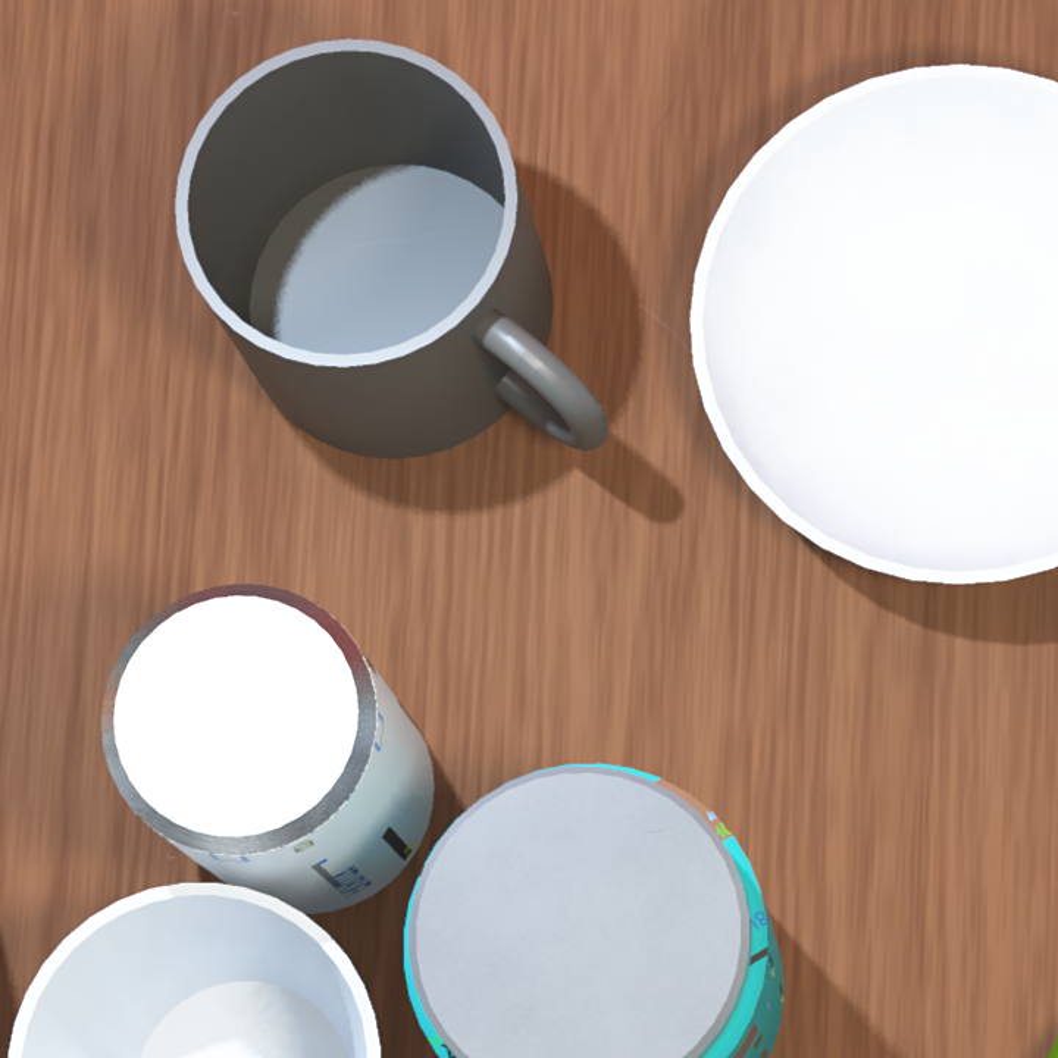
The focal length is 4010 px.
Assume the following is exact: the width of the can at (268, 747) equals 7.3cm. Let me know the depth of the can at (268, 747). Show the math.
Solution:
Actual size ≈ 7.3 cm (your figure)
Edge pixels: (158, 834), (375, 672)
Size in pixels = √((375 − 158)² + (834 − 672)²) = 271 px
Distance = focal length × actual size ÷ size in pixels = 4010 × 7.3 ÷ 271 = 108.0 cm
